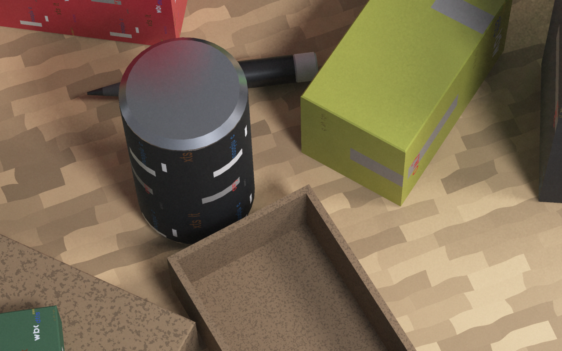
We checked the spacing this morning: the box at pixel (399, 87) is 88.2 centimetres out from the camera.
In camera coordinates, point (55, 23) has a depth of 95.7 centimetres.
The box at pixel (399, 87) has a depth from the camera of 88.2 centimetres.
